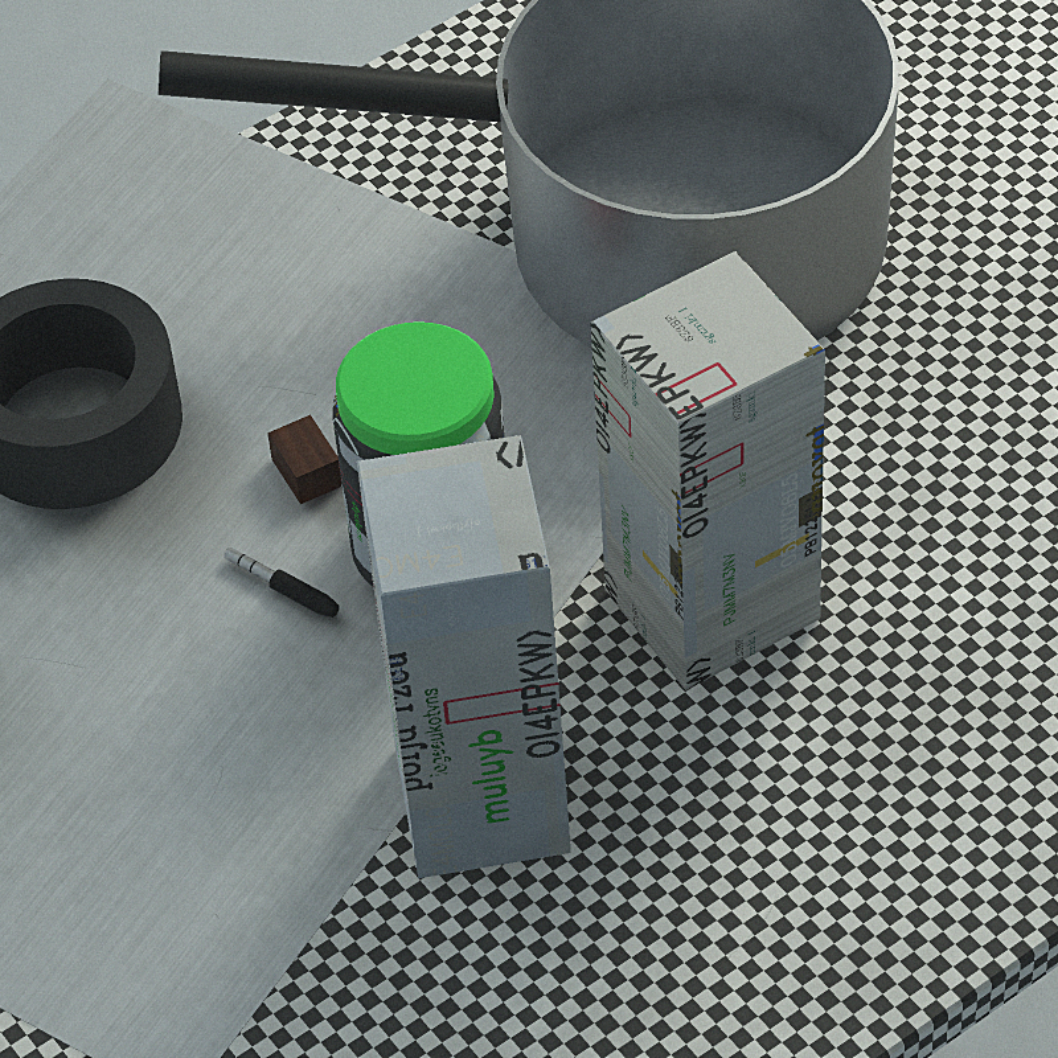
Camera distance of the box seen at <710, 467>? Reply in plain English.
The z-distance from the camera to the box seen at <710, 467> is 1.63 metres.
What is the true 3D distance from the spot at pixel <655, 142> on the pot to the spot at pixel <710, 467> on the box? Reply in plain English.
The distance from the spot at pixel <655, 142> on the pot to the spot at pixel <710, 467> on the box is 0.38 metres.
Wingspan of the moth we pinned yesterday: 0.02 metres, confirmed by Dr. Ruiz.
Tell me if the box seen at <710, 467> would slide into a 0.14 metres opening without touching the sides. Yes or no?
yes
